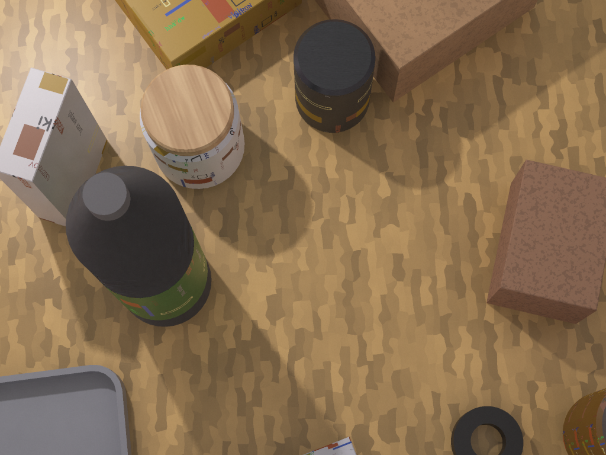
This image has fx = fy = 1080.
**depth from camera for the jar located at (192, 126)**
95.2cm.

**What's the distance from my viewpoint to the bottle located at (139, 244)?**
77.6cm.

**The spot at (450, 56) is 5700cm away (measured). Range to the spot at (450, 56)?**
Roughly 105.9cm. The 5700cm figure must have the wrong number or unit.

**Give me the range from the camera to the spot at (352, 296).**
102.9cm.

